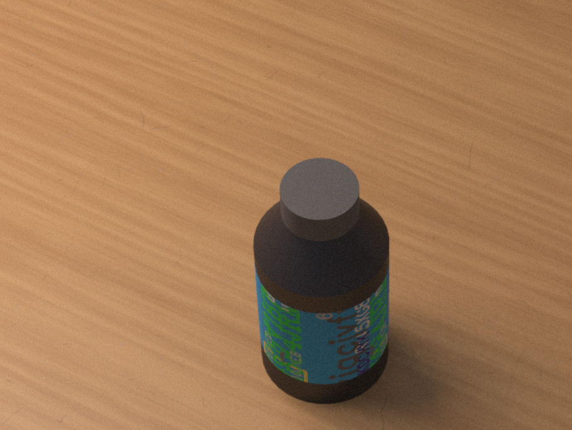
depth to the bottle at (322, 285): 30.1 in
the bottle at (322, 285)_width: 2 in
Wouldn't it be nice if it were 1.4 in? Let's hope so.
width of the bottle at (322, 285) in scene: 2 in
